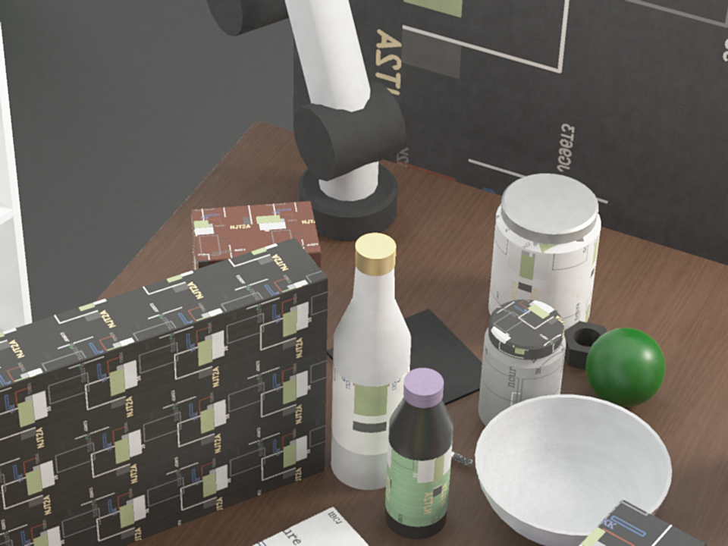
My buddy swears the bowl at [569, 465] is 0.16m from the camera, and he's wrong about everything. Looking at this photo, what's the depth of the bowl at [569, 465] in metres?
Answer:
About 1.69m.
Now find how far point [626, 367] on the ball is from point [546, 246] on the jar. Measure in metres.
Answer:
Straight line: 0.12m.
